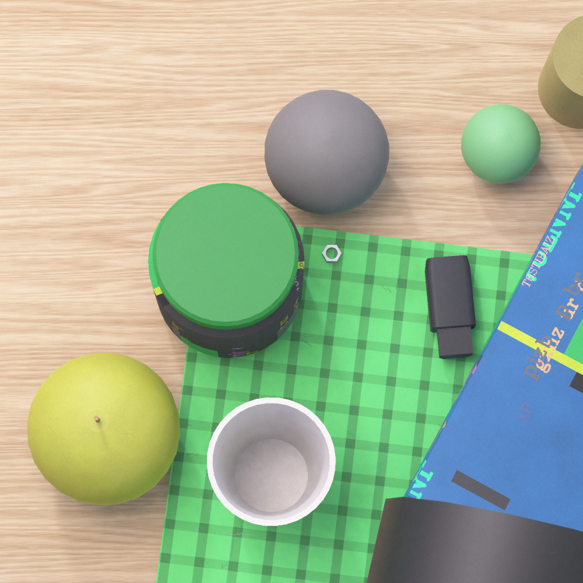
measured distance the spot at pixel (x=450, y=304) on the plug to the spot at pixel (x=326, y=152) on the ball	11.6 centimetres
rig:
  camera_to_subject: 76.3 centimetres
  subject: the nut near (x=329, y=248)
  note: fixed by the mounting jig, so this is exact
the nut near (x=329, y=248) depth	76.3 centimetres
